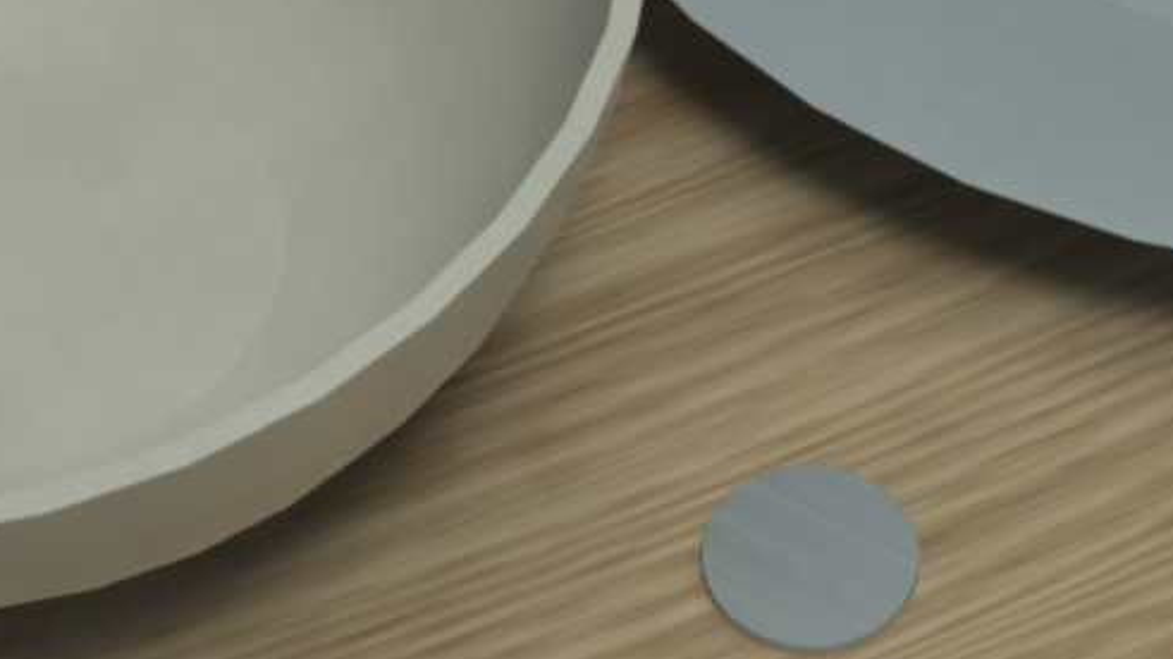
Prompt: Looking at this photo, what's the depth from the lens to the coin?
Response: 30.6 cm

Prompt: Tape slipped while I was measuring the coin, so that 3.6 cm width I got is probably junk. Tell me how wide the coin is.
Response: 2.5 cm

